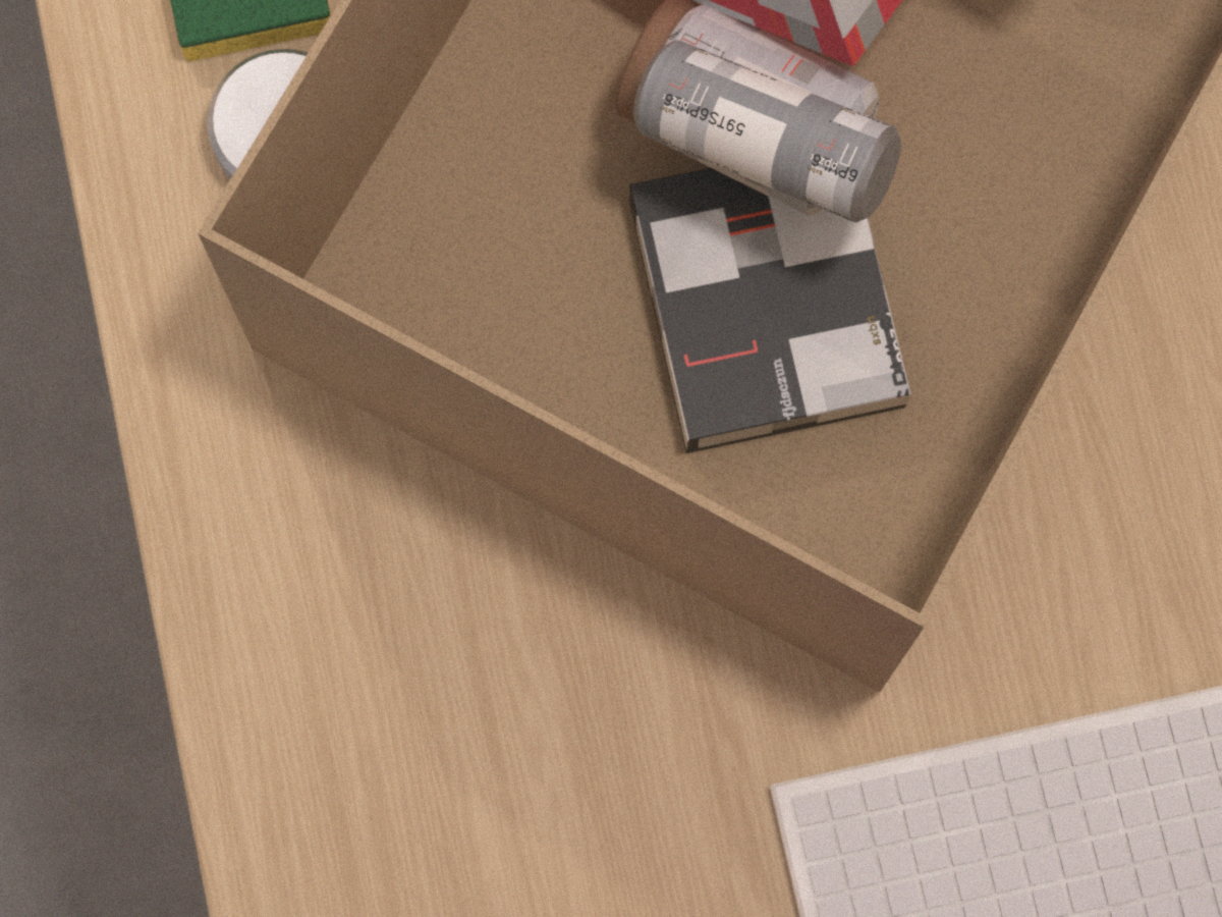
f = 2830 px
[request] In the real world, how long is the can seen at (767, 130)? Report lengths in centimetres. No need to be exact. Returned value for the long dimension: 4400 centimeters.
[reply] That 4400 centimeters doesn't fit this picture. I'd estimate 14 centimeters.
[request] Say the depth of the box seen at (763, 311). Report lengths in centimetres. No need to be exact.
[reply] 156 centimeters
